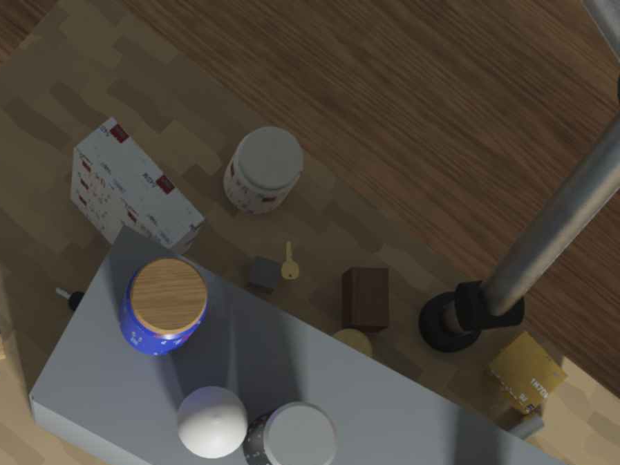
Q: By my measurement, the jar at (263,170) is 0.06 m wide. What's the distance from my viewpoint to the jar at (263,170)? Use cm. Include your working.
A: Real size ≈ 6.0 cm (given)
Endpoints: (234, 155), (293, 185)
Size in the image = √((293 - 234)² + (185 - 155)²) = 66 px
Focal length ≈ 1230 px
Distance = focal length × real size / size in the image = 1230 × 6.0 / 66 = 111.8 cm
